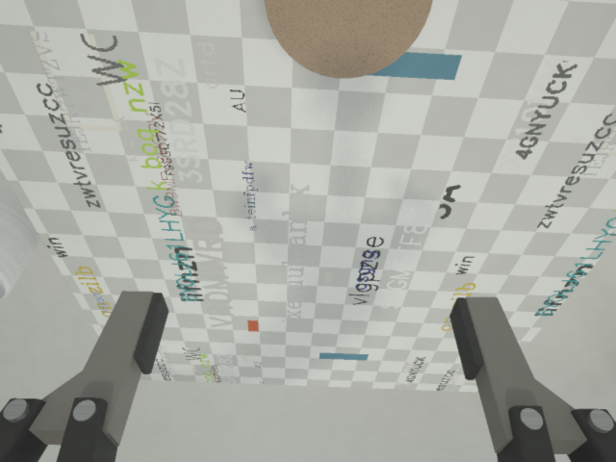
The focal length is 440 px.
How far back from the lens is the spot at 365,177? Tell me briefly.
Looks like 0.329 m.
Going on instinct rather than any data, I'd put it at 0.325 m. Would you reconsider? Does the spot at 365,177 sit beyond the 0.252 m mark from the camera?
Yes.
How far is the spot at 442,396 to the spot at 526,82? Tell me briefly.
Approximately 2.72 m.
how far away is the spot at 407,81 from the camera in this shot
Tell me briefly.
Depth: 0.272 m.
